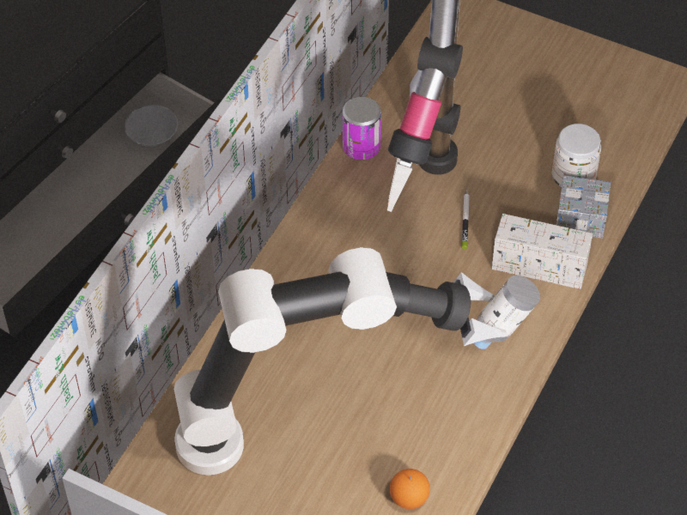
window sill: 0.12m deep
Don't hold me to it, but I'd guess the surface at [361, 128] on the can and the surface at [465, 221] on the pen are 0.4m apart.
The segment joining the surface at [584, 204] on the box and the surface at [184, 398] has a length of 0.9m.
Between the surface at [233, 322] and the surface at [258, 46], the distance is 1.9m.
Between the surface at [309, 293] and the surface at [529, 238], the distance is 0.6m.
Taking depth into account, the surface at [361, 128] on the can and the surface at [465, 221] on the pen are 0.3m apart.
